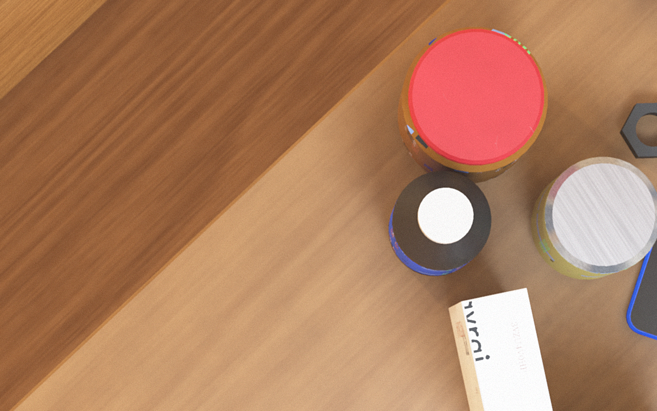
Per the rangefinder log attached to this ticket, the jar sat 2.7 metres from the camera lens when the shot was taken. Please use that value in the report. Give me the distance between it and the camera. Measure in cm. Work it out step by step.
Depth ≈ 270.0 cm (from the question)
Answer: 270.0 cm
